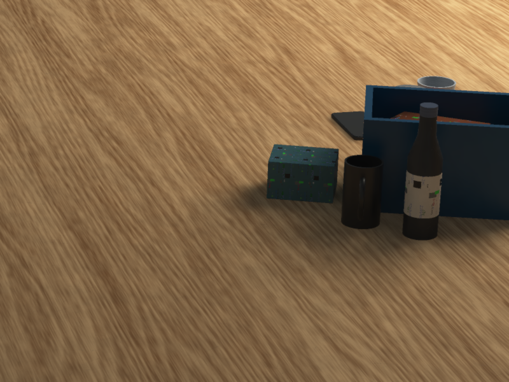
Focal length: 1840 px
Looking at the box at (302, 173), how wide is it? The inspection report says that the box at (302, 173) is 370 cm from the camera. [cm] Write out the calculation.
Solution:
Depth = 370.0 cm (from the question)
Edges: (268, 171), (336, 176)
Apparent span = √((336 − 268)² + (176 − 171)²) = 68 px
Real span = depth × apparent span ÷ focal length = 370.0 × 68 ÷ 1840 = 13.7 cm
